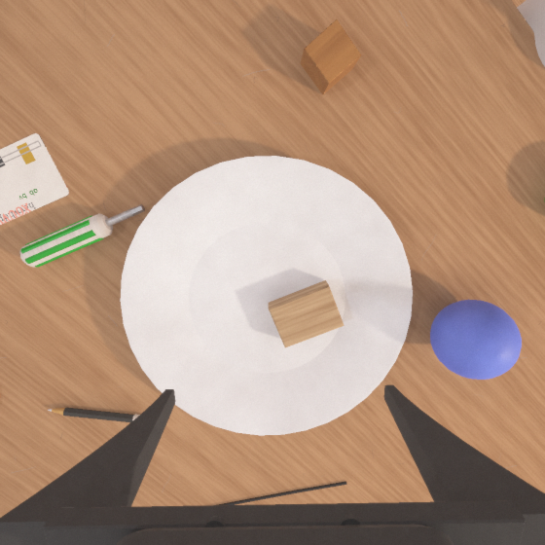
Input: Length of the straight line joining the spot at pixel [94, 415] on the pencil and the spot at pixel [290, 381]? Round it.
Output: 0.19 metres
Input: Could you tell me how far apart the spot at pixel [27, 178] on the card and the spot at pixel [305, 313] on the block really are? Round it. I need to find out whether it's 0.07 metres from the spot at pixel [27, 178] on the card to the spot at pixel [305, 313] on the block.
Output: 0.26 metres
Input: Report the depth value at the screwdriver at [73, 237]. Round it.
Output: 0.28 metres
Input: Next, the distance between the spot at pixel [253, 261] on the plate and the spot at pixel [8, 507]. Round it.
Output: 0.38 metres
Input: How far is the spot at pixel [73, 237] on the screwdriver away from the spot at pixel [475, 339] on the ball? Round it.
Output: 0.33 metres
